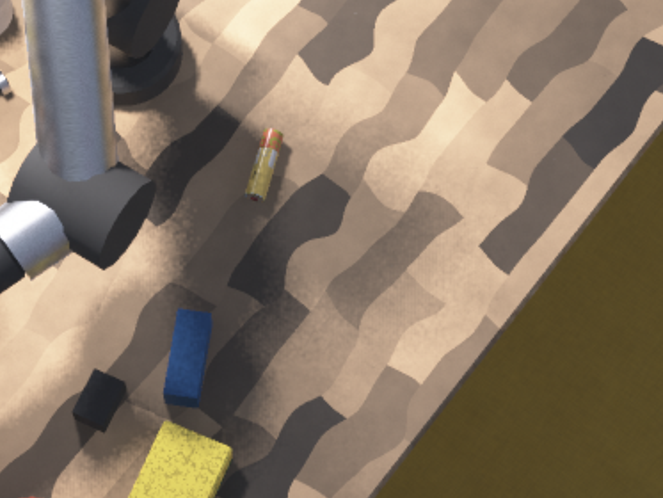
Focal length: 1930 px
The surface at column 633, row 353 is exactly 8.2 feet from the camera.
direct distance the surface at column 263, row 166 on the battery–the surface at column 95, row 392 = 0.8 feet
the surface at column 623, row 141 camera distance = 5.7 feet
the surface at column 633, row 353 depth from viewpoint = 8.2 feet
